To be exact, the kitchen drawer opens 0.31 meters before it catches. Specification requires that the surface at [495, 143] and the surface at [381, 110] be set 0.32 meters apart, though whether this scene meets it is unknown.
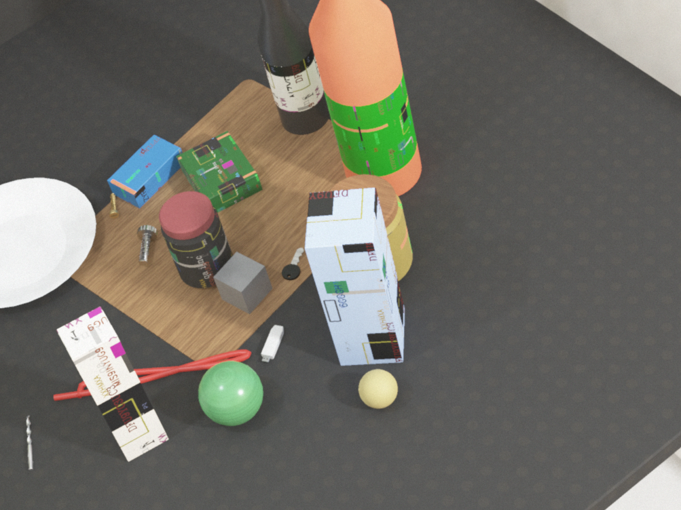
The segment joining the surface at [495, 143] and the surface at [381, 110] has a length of 0.19 meters.
